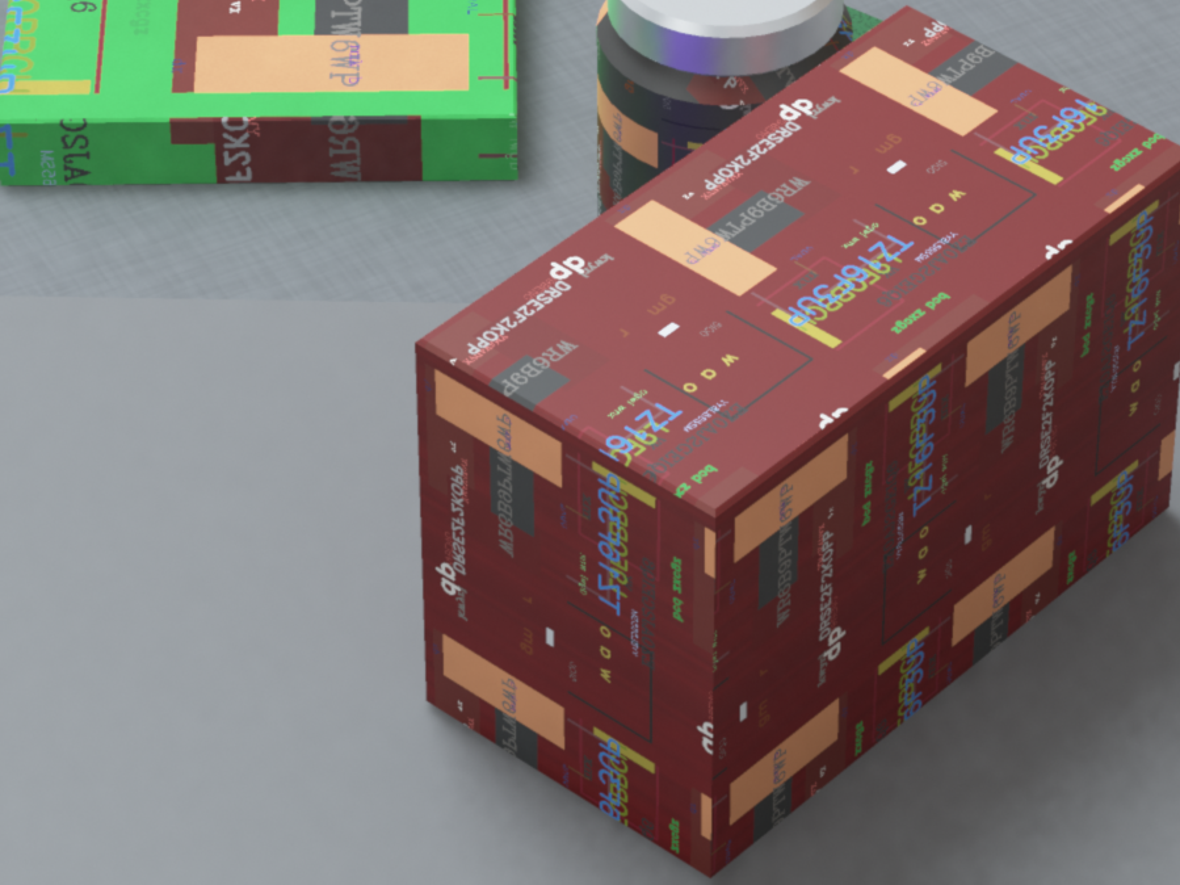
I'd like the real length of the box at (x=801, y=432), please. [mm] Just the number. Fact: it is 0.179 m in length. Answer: 179
